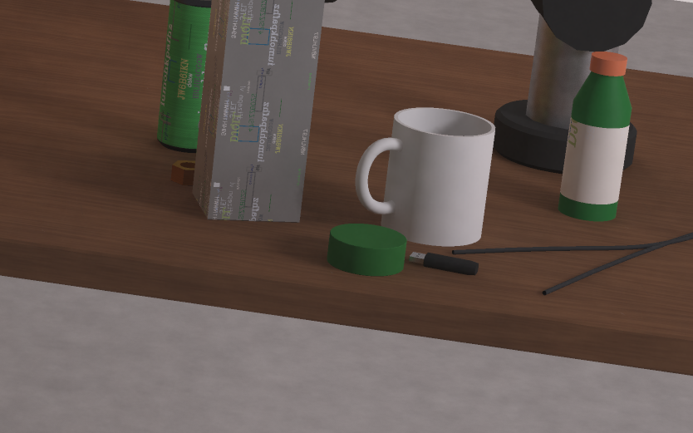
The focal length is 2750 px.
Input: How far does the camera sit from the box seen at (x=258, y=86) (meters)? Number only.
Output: 2.15
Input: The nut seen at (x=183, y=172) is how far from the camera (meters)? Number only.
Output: 2.26
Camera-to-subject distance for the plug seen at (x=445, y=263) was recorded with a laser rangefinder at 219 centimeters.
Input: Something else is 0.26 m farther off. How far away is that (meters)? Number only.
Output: 2.45
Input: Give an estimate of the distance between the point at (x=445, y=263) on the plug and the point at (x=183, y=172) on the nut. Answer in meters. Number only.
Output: 0.27
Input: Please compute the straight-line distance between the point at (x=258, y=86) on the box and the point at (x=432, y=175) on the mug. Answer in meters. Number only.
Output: 0.16
